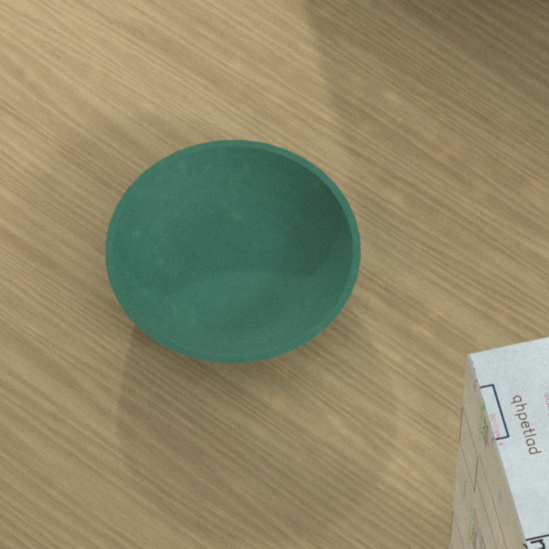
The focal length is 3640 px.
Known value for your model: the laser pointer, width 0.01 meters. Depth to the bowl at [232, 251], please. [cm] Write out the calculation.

Actual span ≈ 9.6 cm
Edge pixels: (105, 255), (360, 247)
Span in pixels = √((360 - 105)² + (255 - 247)²) = 255 px
Depth = focal length × actual span / span in pixels = 3640 × 9.6 / 255 = 137.0 cm
